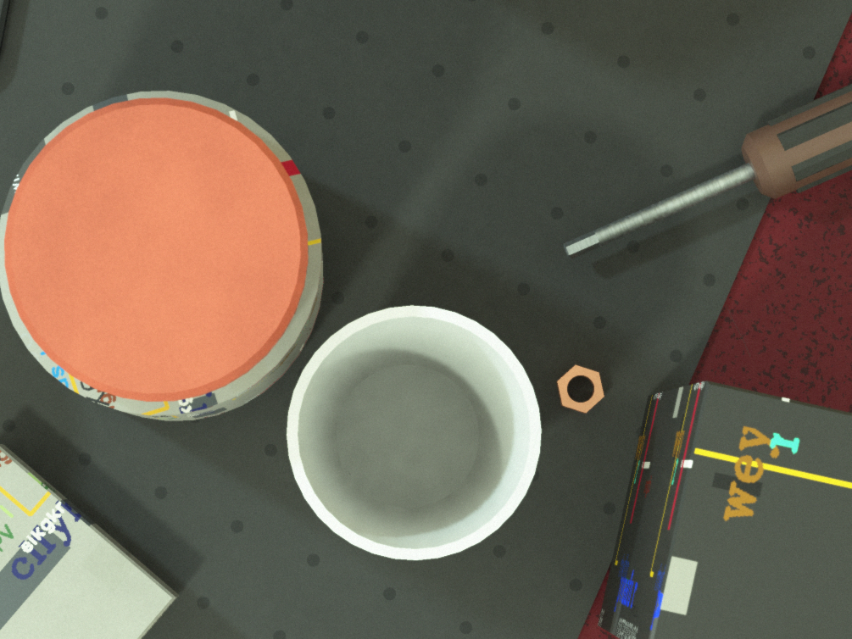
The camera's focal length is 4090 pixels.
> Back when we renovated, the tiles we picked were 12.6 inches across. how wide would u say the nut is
0.5 inches
